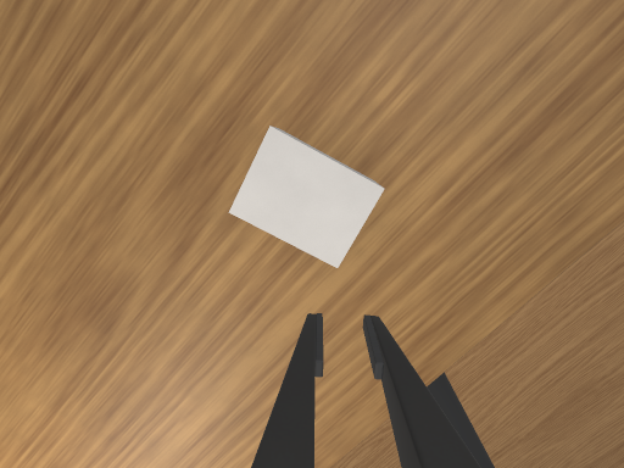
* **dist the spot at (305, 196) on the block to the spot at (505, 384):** 1.175m.
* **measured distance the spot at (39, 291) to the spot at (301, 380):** 0.327m.
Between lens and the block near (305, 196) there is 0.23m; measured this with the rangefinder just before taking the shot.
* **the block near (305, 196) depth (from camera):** 0.23m.
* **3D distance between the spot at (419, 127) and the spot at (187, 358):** 0.284m.
